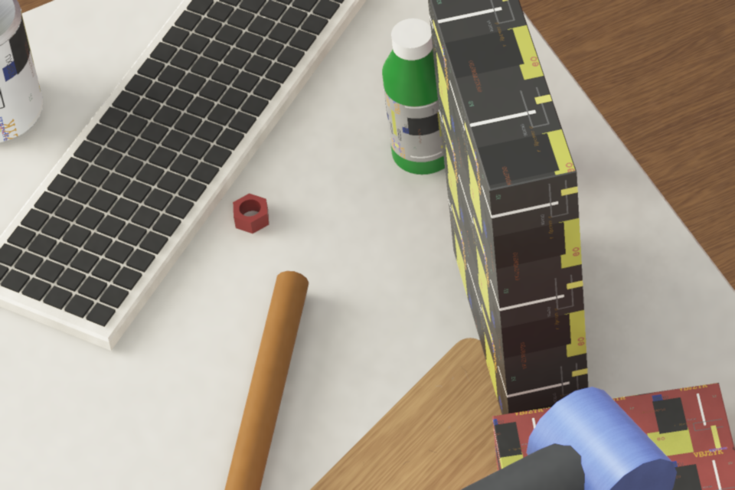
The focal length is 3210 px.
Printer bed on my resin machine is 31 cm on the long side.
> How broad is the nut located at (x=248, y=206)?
3 cm.
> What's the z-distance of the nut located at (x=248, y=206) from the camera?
244 cm.
